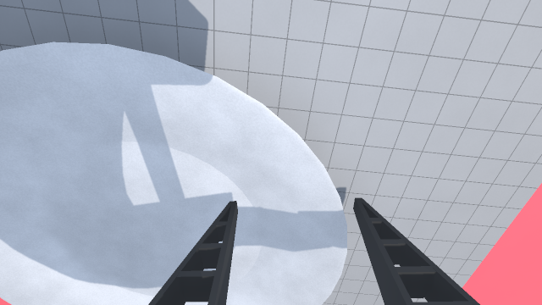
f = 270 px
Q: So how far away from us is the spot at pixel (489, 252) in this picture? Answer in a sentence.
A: The spot at pixel (489, 252) has a depth from the camera of 19.4 cm.
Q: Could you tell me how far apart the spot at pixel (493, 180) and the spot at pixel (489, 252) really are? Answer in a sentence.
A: Measured point to point, the spot at pixel (493, 180) and the spot at pixel (489, 252) are 7 cm apart.
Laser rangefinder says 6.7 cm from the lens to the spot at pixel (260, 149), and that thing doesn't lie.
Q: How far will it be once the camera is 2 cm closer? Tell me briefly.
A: Going by the figure you gave, it's 4.7 cm.
